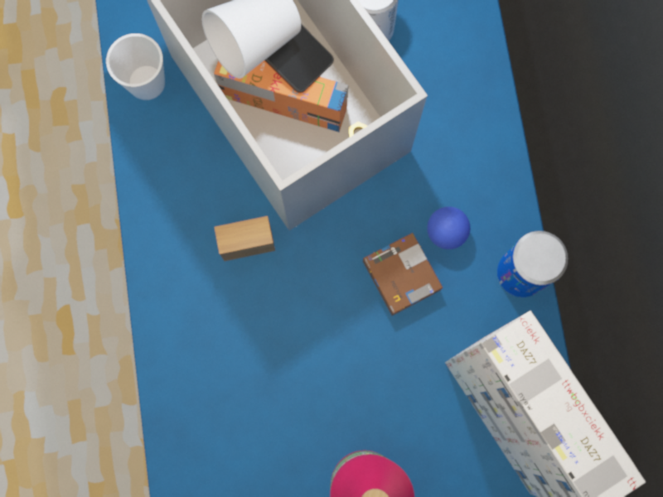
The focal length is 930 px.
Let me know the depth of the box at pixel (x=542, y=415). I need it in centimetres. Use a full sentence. Seen from the camera, the box at pixel (x=542, y=415) lies at a depth of 91.1 cm.
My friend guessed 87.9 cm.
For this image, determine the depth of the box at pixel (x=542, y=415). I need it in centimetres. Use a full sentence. Measured from the camera, the box at pixel (x=542, y=415) is 91.1 cm away.
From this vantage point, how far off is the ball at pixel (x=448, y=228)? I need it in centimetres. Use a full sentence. The depth of the ball at pixel (x=448, y=228) is 119.4 cm.
